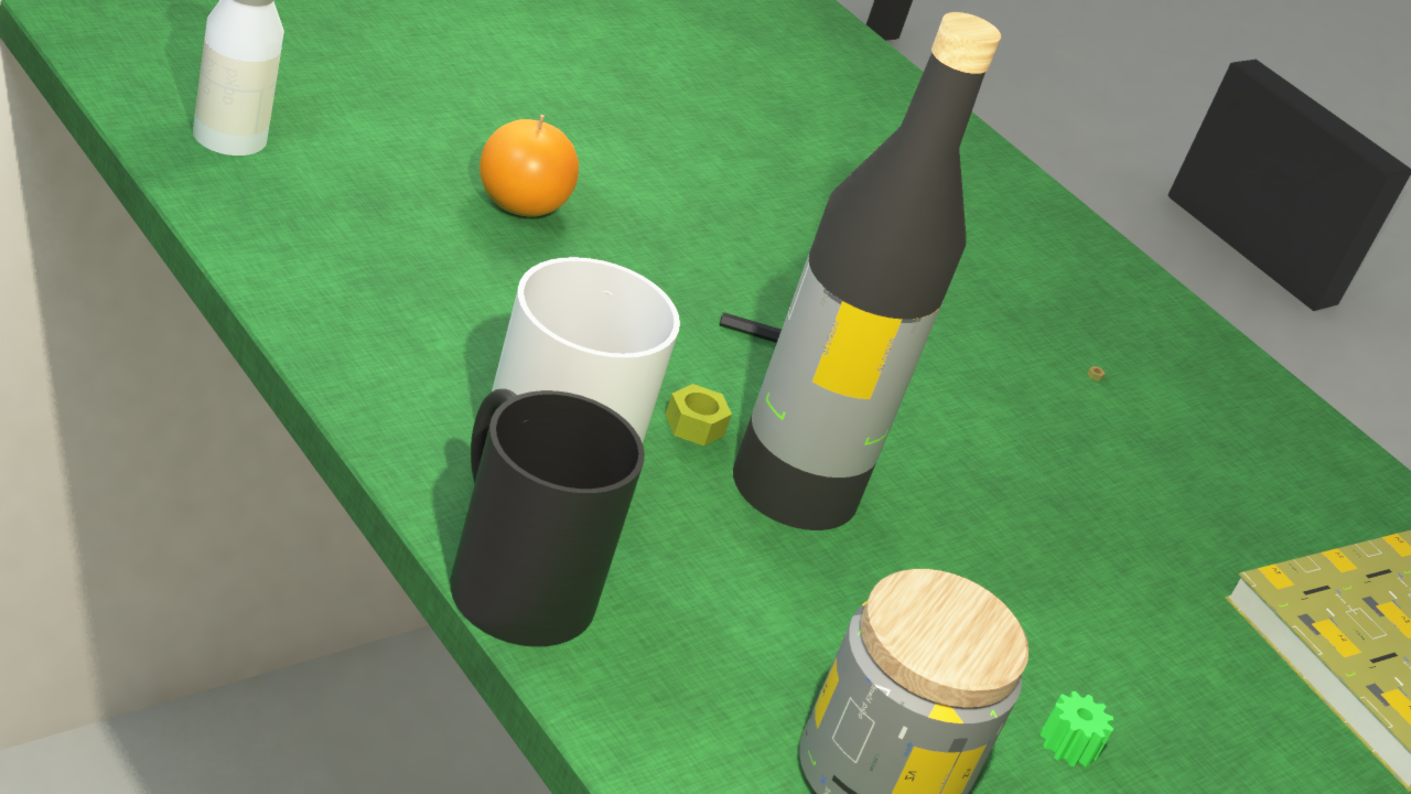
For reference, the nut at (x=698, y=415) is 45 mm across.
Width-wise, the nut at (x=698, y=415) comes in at 45 mm.
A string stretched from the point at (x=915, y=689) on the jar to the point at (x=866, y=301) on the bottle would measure 282 mm.
